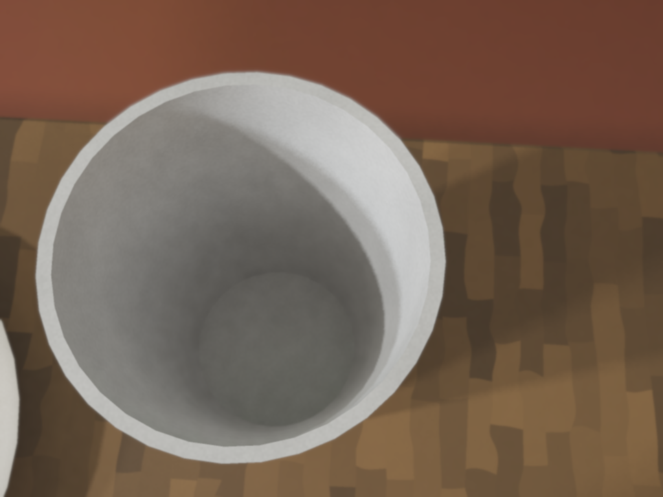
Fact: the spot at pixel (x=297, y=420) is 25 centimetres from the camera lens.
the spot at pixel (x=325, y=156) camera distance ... 19 centimetres
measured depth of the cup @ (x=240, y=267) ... 25 centimetres
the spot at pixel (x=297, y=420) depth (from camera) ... 25 centimetres
